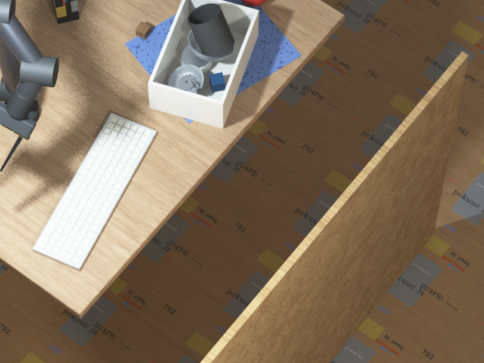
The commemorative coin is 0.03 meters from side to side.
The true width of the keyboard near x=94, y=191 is 0.13 meters.
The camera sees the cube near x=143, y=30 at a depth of 5.3 meters.
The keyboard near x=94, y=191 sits 5.07 meters from the camera.
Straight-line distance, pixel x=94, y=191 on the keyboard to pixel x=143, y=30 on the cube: 0.49 meters.
